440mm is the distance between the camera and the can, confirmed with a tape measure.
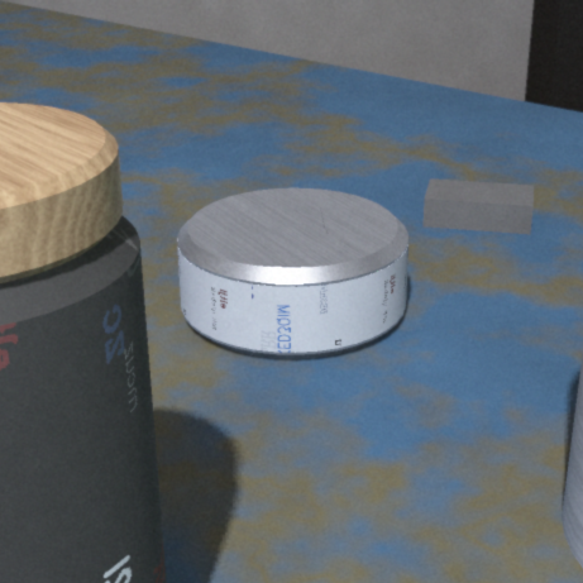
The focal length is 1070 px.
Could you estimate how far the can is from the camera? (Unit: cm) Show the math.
Distance = 44.0 cm, as given
No estimate is needed, so the answer is 44.0 cm.
